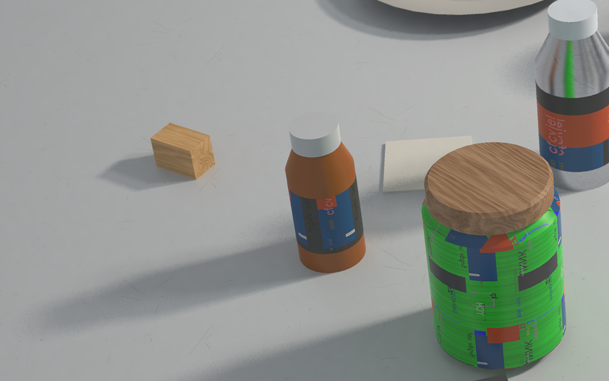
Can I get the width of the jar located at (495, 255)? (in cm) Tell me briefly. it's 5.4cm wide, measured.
Measured across, the jar located at (495, 255) comes to 5.4cm.

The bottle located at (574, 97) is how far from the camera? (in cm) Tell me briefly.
Seen from the camera, the bottle located at (574, 97) lies at a depth of 75cm.

